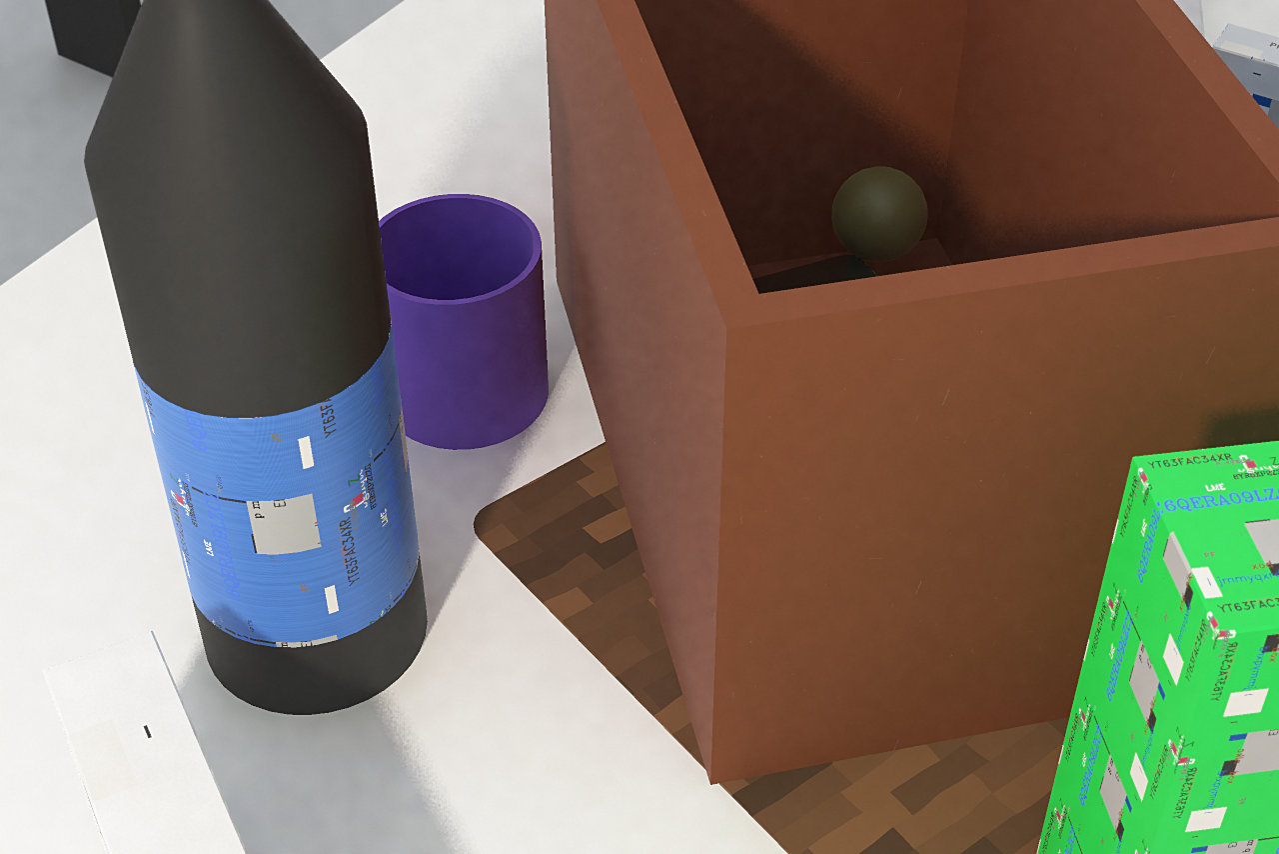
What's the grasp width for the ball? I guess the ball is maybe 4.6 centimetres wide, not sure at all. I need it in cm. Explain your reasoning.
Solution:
Distance from the camera ≈ 84.8 cm
Edges: (836, 235), (921, 193)
Size in the image = sqrt((921 - 836)^2 + (235 - 193)^2) = 95 px
Focal length ≈ 1910 px
Real size = distance from the camera * size in the image / focal length = 84.8 * 95 / 1910 = 4.2 cm
